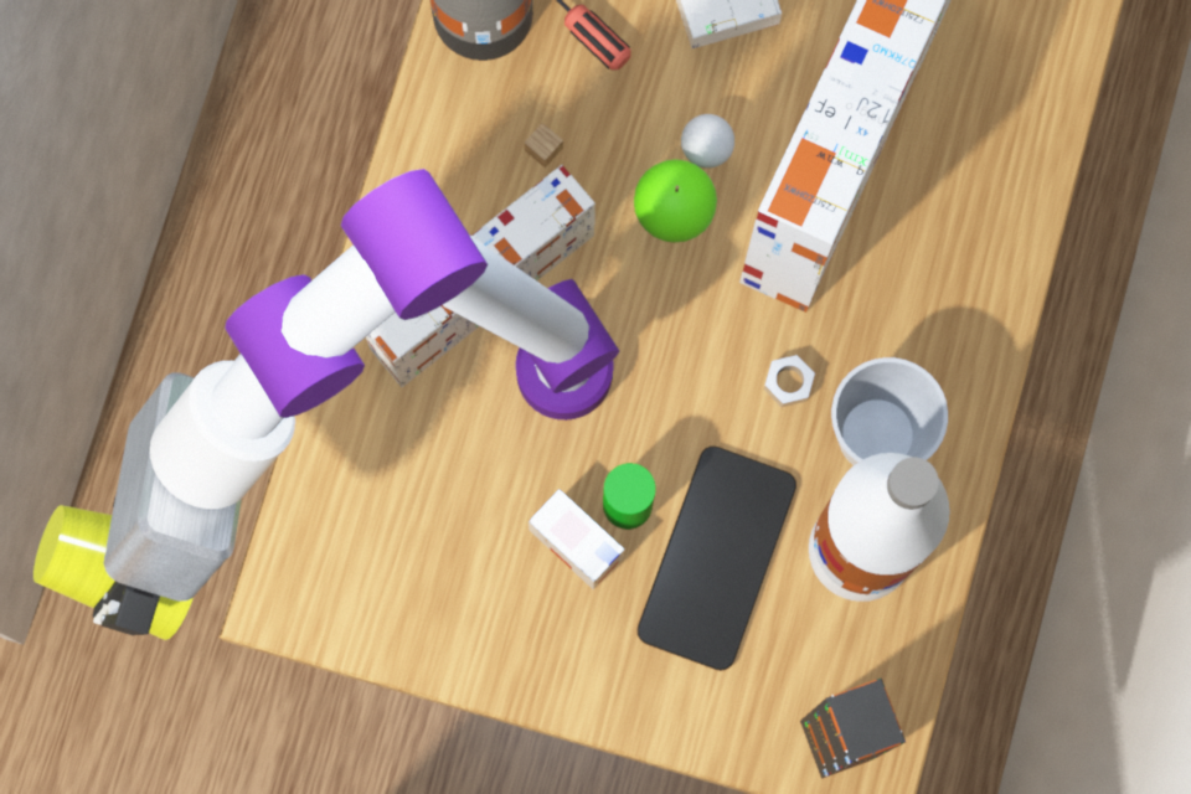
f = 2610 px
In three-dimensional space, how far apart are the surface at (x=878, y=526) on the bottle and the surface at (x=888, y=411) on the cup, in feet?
0.8 feet
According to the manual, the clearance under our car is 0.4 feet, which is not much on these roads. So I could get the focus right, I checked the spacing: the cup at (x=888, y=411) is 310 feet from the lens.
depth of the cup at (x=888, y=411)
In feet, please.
That 310 feet doesn't fit this picture. I'd estimate 6.3 feet.
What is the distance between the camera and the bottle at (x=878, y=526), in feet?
5.5 feet
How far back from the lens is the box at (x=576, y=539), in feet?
6.1 feet
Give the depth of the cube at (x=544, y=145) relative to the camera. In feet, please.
6.3 feet
